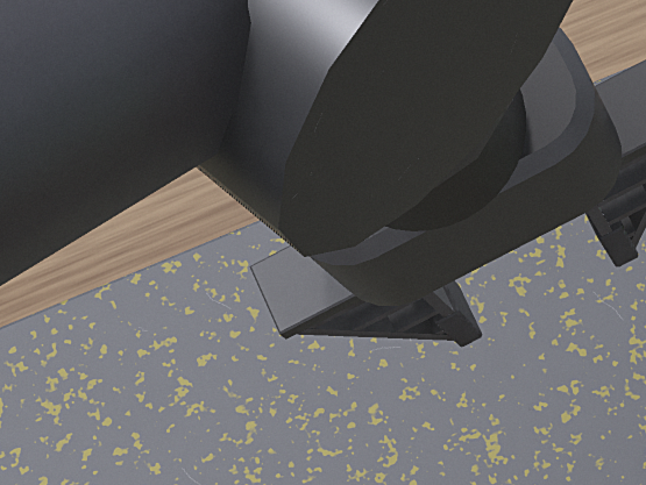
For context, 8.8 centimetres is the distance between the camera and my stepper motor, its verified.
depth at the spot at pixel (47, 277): 193.2 centimetres.
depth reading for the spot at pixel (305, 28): 29.9 centimetres.
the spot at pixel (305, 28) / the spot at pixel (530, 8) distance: 5.6 centimetres.
